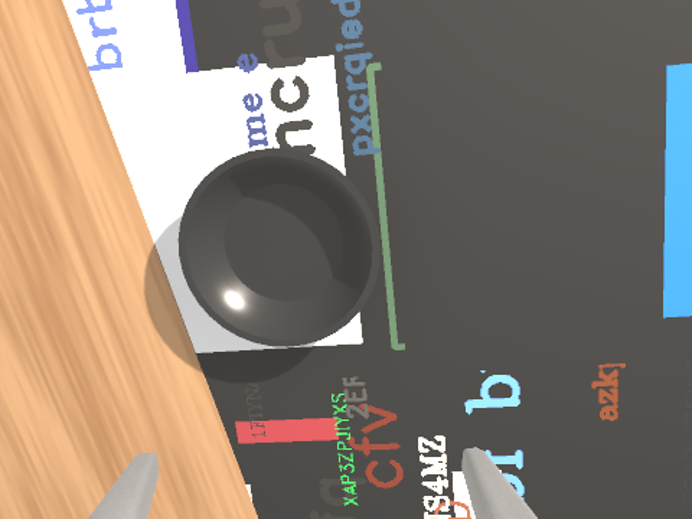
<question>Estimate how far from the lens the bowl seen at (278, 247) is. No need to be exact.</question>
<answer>27 cm</answer>
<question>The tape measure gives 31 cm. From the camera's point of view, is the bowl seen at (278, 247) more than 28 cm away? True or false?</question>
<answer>true</answer>
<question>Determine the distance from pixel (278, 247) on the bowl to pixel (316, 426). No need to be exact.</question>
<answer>9 cm</answer>
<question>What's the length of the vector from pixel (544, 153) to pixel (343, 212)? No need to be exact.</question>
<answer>9 cm</answer>
